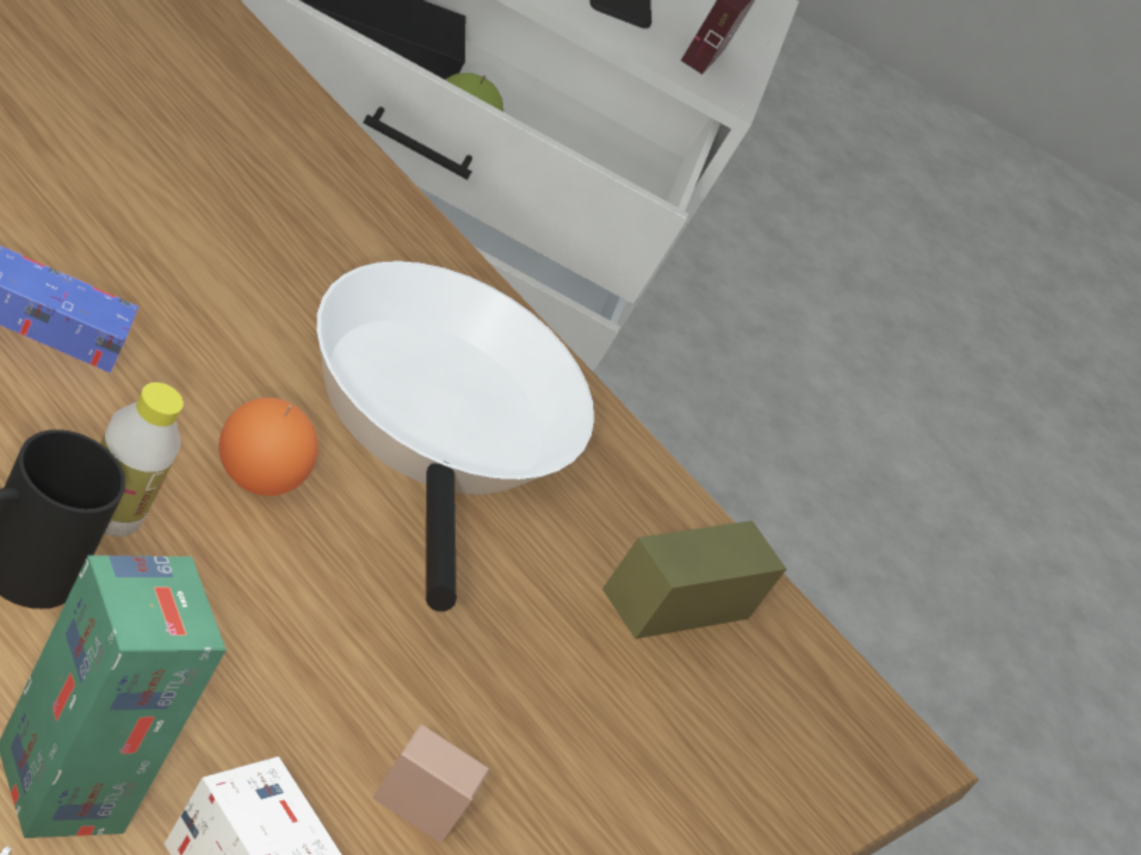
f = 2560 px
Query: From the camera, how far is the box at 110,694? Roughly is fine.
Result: 1.5 metres
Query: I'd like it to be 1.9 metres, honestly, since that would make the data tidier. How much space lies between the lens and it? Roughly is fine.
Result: 1.5 metres
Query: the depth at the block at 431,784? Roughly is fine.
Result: 1.7 metres
